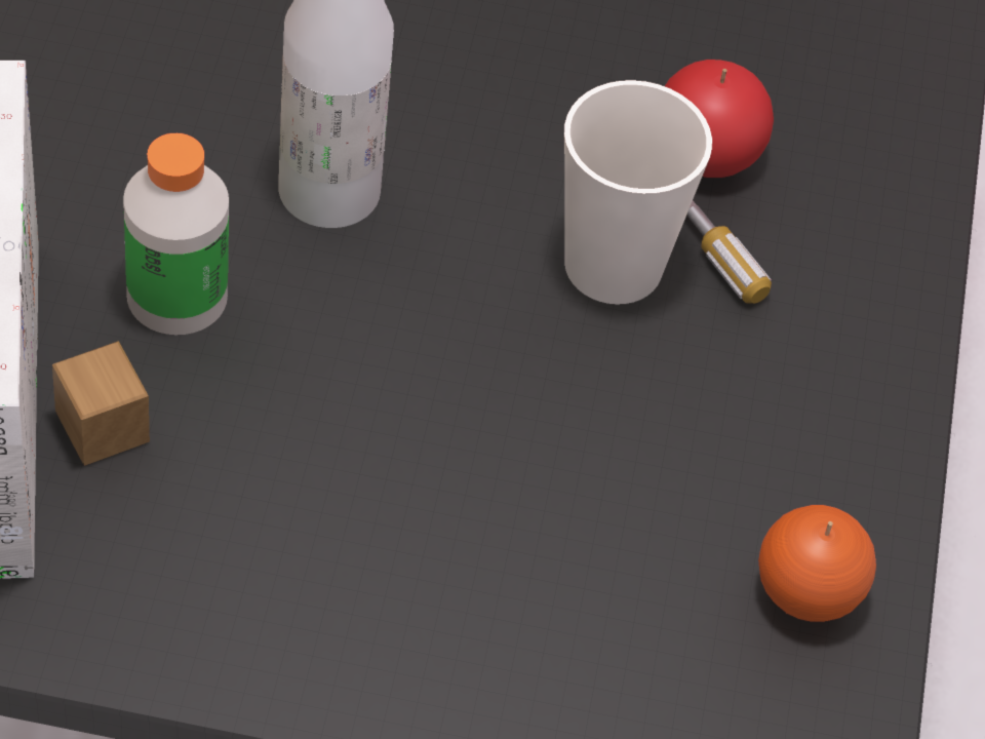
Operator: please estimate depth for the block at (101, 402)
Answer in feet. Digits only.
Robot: 4.8
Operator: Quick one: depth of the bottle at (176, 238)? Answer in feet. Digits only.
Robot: 4.9
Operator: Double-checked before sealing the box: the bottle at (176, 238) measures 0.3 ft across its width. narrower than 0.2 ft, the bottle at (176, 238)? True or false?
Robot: False
